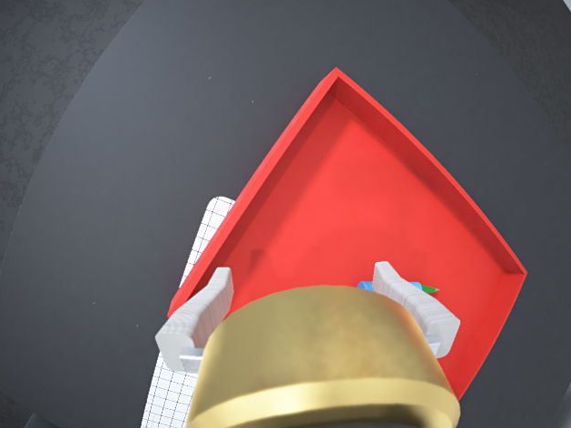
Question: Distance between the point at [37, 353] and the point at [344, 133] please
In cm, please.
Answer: 31.5 cm

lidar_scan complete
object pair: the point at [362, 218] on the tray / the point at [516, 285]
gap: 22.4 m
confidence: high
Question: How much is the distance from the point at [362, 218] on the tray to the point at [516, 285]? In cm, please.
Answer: That 22.4 m doesn't fit this picture. I'd estimate 22.4 cm.

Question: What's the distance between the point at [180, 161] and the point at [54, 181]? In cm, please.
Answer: 10 cm

